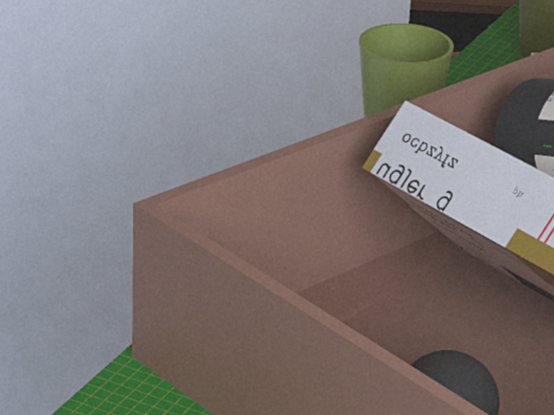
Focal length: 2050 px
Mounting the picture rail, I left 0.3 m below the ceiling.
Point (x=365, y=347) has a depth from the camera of 1.2 m.
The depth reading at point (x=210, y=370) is 1.3 m.
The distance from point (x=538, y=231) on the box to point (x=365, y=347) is 0.2 m.
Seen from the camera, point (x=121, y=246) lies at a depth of 2.1 m.
